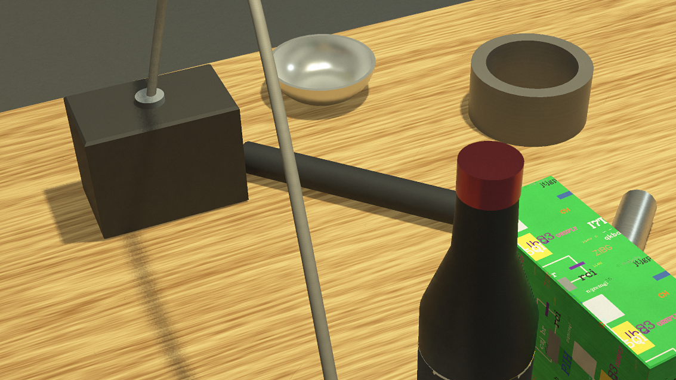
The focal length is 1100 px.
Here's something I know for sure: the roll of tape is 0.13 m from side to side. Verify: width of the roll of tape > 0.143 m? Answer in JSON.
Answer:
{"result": false}
